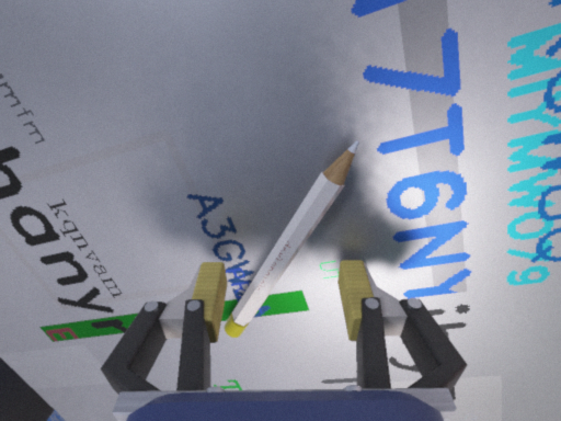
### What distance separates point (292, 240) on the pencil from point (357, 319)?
about 0.04 m

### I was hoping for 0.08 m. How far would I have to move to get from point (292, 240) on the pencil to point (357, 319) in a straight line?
about 0.04 m

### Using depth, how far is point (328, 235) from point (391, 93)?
about 0.06 m

